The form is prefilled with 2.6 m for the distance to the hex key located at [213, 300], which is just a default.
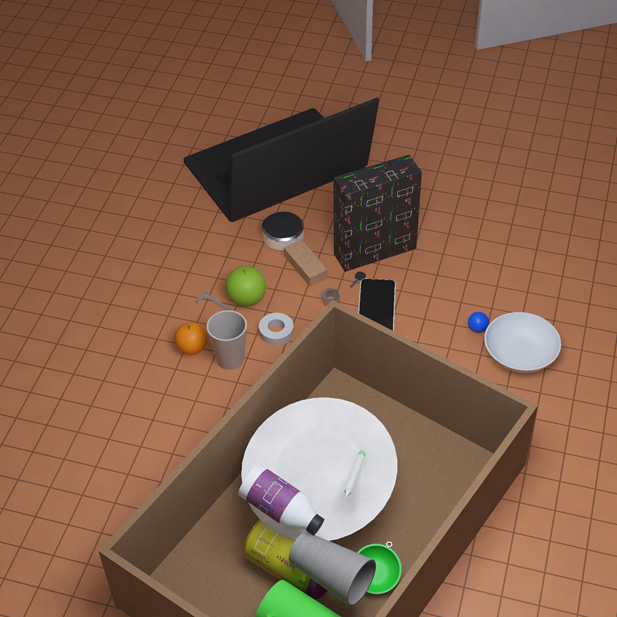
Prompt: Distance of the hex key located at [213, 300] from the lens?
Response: Close to 2.3 m.

